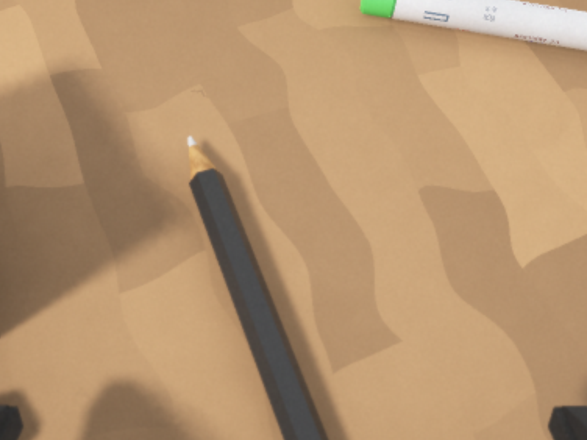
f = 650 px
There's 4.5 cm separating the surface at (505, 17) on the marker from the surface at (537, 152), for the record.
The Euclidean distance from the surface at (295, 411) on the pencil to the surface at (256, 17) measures 12.6 cm.
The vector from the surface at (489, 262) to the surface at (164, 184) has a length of 8.7 cm.
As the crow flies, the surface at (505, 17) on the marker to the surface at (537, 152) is 4.5 cm.
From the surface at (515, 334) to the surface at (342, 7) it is 11.7 cm.
